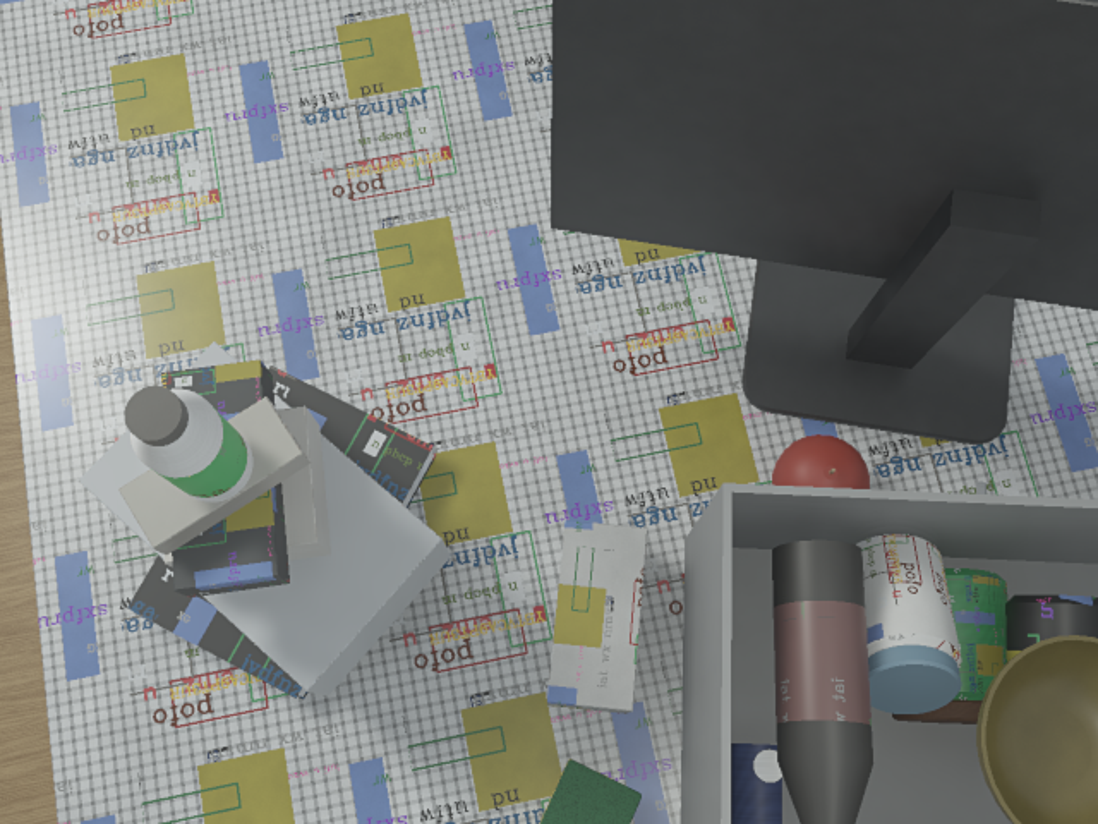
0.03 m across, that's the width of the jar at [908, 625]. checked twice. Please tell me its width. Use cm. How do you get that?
True size = 3.0 cm, as given
Answer: 3.0 cm
